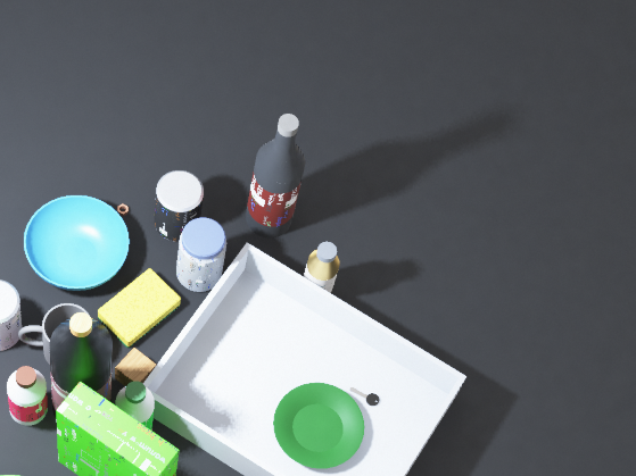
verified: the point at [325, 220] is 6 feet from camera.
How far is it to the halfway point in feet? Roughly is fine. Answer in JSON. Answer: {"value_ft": 3}
